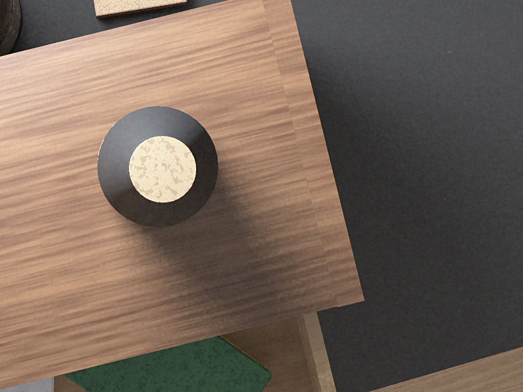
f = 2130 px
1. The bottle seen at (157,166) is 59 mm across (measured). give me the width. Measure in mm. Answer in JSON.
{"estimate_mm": 59}
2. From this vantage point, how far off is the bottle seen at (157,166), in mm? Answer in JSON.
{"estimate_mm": 958}
